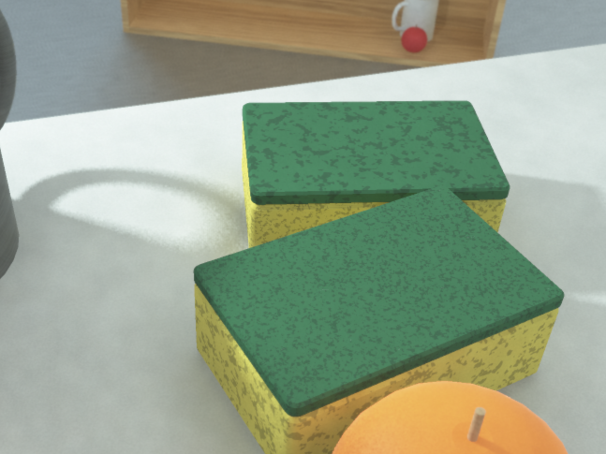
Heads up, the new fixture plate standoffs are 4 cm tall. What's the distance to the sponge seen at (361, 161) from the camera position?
Depth: 35 cm.
